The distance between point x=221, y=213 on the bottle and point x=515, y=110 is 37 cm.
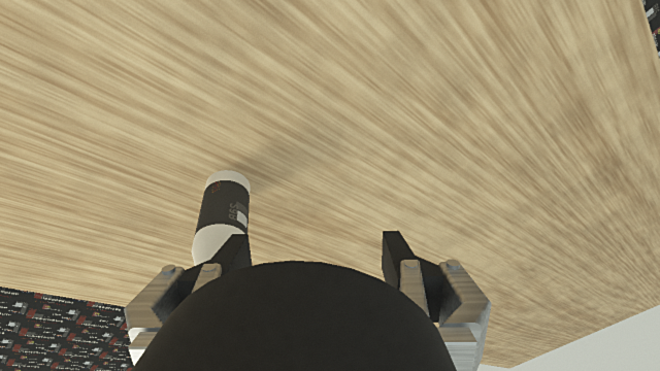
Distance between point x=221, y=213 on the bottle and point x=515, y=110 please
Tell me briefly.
The distance from point x=221, y=213 on the bottle to point x=515, y=110 is 37 cm.

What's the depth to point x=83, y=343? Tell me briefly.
In camera coordinates, point x=83, y=343 has a depth of 257.3 cm.

